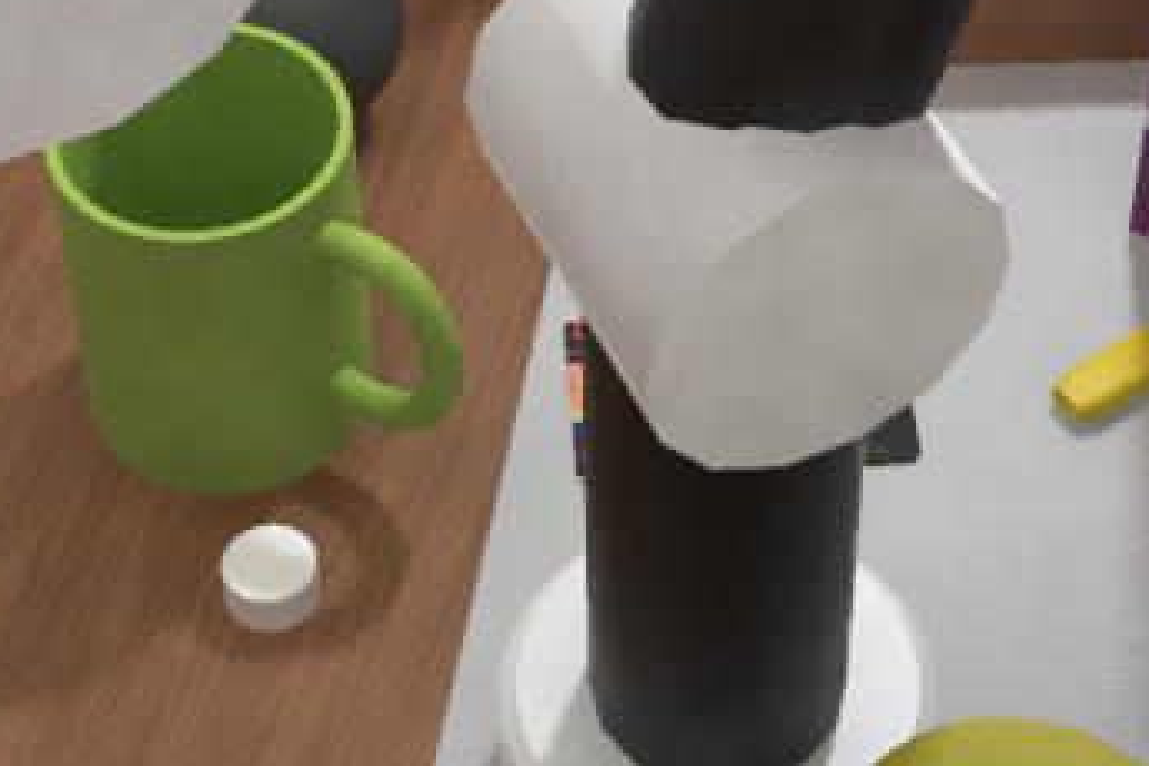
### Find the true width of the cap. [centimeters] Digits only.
2.2

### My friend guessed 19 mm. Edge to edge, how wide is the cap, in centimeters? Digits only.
2.2

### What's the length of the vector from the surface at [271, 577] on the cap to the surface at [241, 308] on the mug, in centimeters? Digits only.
6.7

